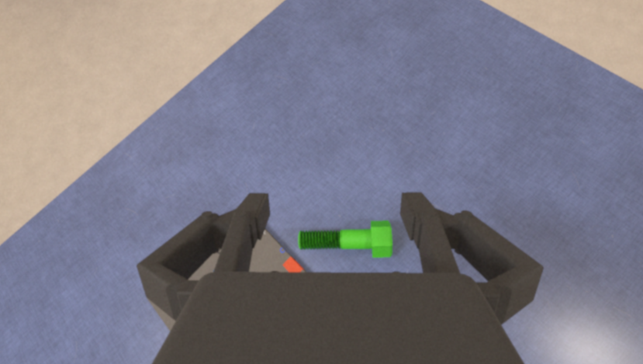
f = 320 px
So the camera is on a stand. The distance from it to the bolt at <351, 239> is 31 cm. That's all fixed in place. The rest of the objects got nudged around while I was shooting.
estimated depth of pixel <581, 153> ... 32.9 cm.
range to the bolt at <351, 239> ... 31 cm.
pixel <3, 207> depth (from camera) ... 141.2 cm.
